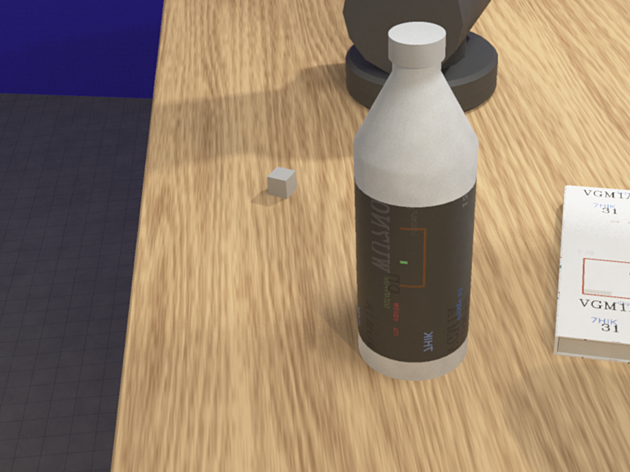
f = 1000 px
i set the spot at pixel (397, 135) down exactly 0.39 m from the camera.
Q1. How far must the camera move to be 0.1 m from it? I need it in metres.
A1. 0.29 m

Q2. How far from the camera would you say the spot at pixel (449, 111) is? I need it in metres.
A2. approximately 0.392 m

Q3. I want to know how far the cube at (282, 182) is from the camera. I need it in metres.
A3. approximately 0.578 m

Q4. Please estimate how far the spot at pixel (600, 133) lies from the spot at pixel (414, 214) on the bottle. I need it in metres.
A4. approximately 0.274 m

